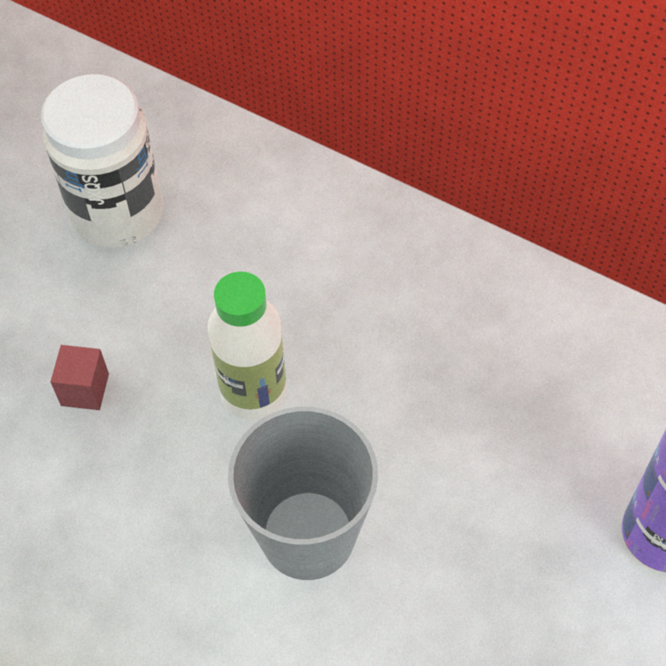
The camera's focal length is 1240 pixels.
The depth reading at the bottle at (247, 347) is 73.2 cm.
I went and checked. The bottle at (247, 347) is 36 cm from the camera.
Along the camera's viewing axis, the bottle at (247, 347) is 36 cm out.
